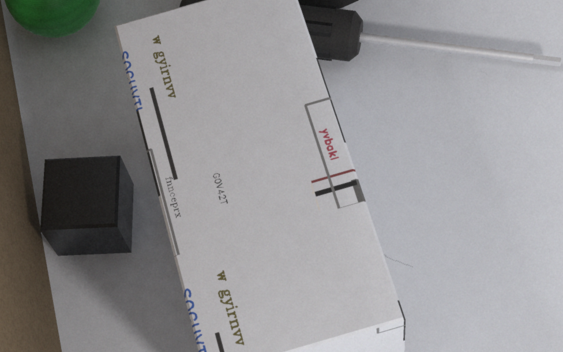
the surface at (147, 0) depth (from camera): 49.6 centimetres
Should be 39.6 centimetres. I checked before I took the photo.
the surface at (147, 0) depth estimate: 39.6 centimetres
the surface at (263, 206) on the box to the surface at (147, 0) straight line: 12.3 centimetres
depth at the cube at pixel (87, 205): 34.4 centimetres
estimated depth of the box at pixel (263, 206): 29.7 centimetres
